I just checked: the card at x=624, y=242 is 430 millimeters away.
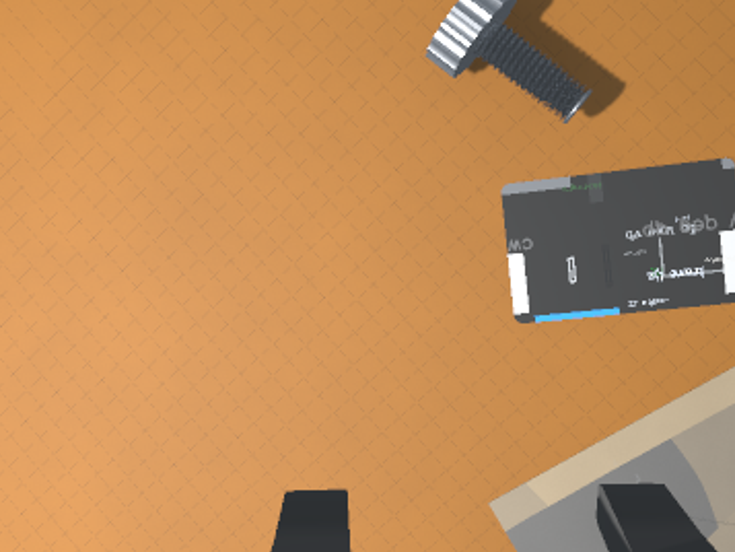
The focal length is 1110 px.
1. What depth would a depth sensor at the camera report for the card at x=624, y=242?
430 millimeters
